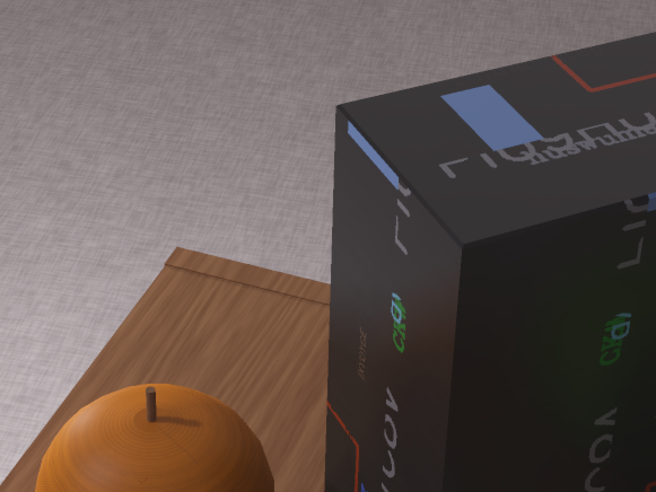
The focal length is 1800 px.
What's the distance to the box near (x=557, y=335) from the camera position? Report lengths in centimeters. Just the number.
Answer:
42
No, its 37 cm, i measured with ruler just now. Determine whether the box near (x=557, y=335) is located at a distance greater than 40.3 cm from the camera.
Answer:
no
